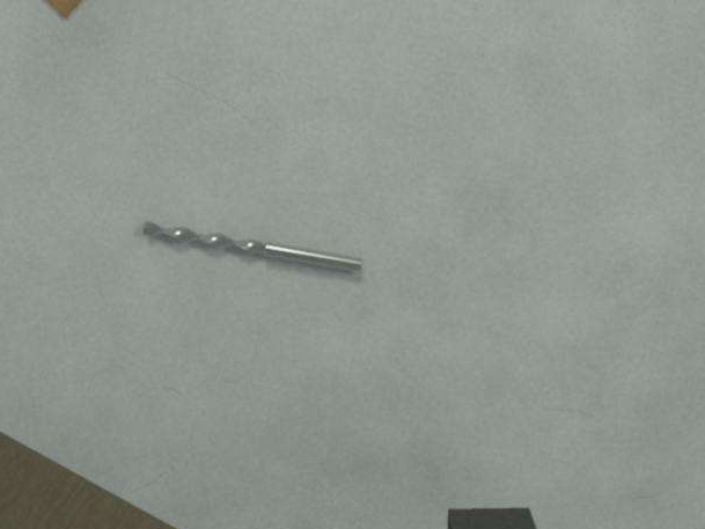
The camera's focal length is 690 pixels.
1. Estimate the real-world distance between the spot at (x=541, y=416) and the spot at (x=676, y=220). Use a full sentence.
In the real scene, the spot at (x=541, y=416) and the spot at (x=676, y=220) are separated by 6.5 cm, point to point.
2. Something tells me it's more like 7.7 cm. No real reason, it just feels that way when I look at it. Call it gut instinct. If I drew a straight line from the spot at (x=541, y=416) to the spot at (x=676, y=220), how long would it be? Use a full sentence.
Measured in 3D, the distance from the spot at (x=541, y=416) to the spot at (x=676, y=220) is 6.5 cm.
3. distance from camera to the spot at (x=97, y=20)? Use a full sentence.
Measured from the camera, the spot at (x=97, y=20) is 15.9 cm away.
